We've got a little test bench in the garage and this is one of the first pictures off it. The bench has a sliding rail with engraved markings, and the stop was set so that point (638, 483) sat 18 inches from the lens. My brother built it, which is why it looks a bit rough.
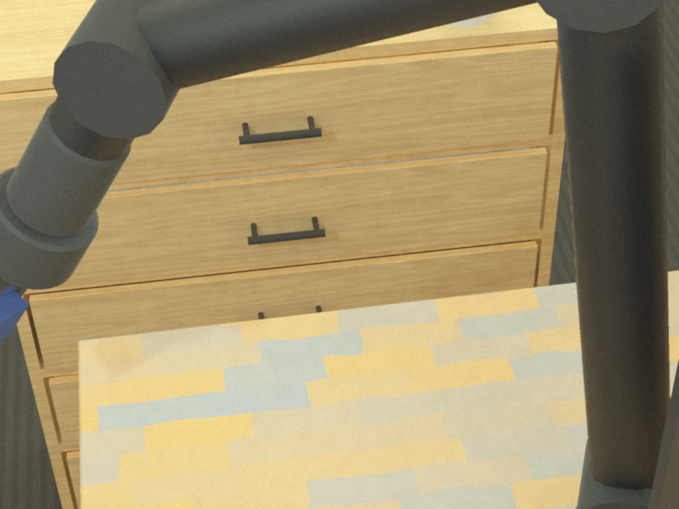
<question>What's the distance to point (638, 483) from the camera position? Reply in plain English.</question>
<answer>That's given as 18 inches.</answer>
